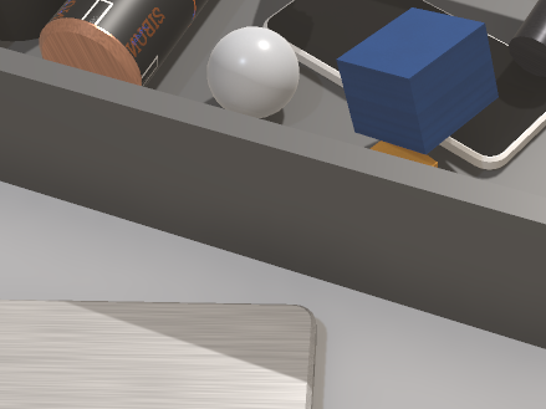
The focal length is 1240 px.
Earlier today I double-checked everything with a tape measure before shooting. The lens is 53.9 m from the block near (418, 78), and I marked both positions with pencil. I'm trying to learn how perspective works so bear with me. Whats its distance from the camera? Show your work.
53.9 m can't be right, so I'll go by the picture.
Actual span: about 7.1 cm
Edges: (353, 125), (486, 34)
Span in the image = sqrt((486 - 353)^2 + (125 - 34)^2) = 161 px
Depth = focal length * actual span / span in the image = 1240 * 7.1 / 161 = 54.7 cm
